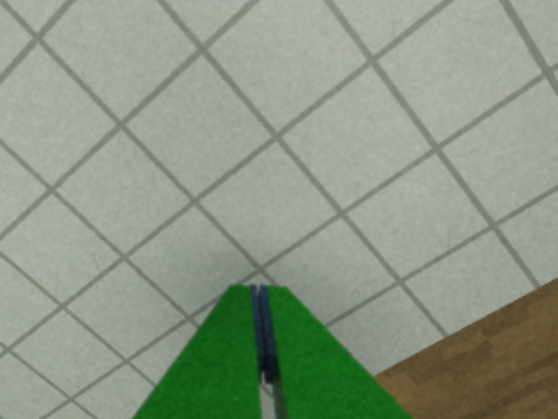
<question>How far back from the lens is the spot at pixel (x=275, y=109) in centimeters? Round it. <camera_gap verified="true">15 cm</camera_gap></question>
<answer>15 cm</answer>
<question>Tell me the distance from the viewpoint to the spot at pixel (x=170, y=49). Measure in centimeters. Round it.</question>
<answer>About 13 cm</answer>
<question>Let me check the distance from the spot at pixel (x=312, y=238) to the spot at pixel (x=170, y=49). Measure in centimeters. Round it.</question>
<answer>About 10 cm</answer>
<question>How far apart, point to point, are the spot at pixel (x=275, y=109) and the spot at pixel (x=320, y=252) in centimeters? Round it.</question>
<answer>About 7 cm</answer>
